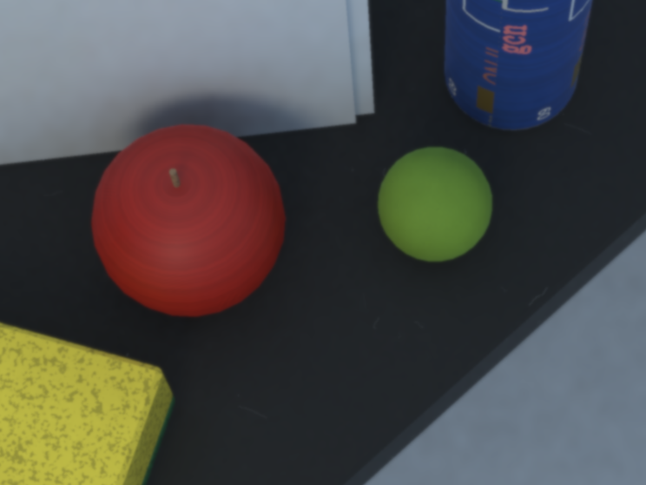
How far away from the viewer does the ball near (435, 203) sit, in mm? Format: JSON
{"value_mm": 596}

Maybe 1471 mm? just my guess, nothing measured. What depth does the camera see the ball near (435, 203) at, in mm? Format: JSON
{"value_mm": 596}

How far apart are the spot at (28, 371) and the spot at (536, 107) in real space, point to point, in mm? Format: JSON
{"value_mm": 214}

